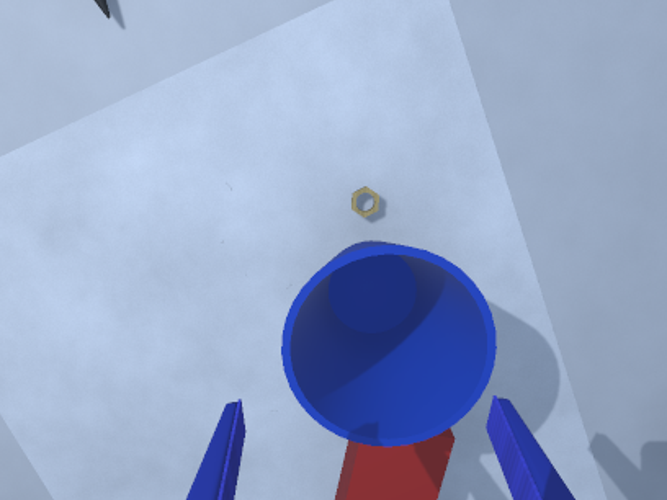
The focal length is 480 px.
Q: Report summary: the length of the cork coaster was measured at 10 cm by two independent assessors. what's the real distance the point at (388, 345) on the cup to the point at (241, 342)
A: They're about 7.9 cm apart.
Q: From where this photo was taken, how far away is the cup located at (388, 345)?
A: The depth is 22.9 cm.
